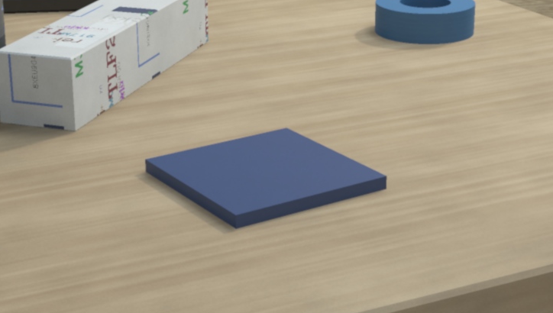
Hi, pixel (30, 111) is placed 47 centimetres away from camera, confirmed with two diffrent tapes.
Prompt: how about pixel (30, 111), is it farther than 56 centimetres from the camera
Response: nope

